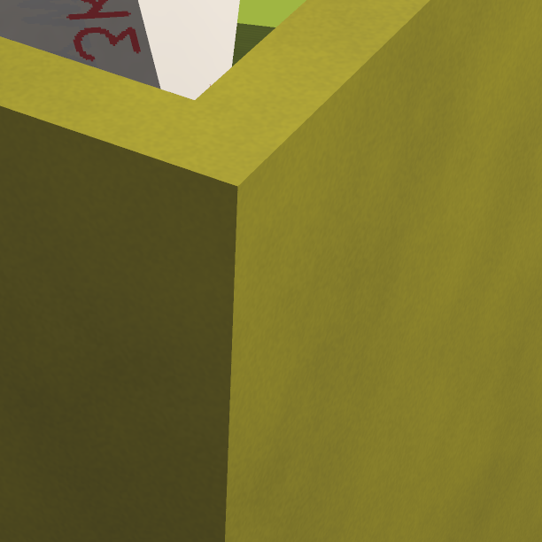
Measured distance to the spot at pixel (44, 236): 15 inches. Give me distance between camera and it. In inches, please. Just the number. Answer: 15
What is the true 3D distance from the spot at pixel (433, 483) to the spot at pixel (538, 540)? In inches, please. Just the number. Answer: 3.7
